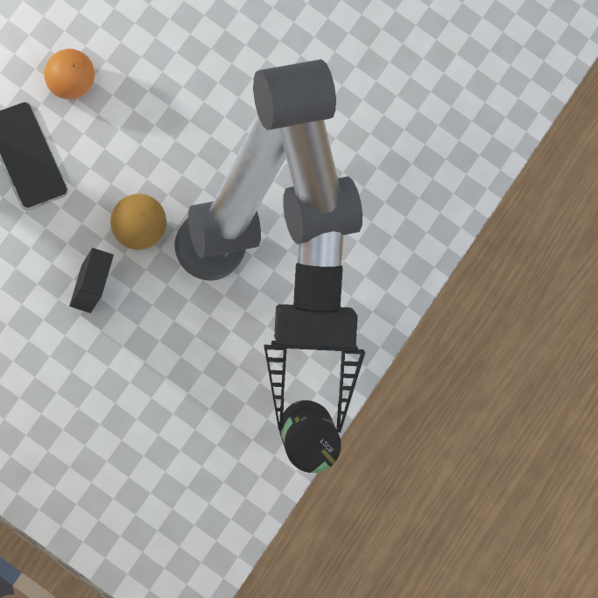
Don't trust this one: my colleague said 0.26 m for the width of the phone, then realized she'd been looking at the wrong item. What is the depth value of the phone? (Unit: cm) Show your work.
Real size ≈ 7.3 cm
Edges: (2, 165), (48, 145)
Apparent size = √((48 − 2)² + (165 − 145)²) = 50 px
Focal length ≈ 2640 px
Distance = focal length × real size ÷ apparent size = 2640 × 7.3 ÷ 50 = 385.4 cm
